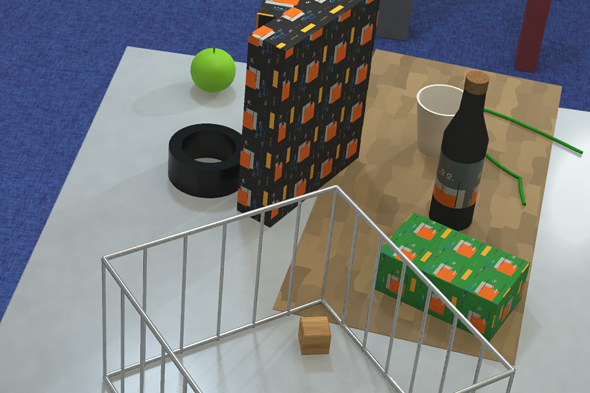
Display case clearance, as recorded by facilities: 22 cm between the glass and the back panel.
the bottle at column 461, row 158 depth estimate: 174 cm
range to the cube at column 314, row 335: 159 cm
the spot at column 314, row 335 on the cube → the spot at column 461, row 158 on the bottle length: 33 cm
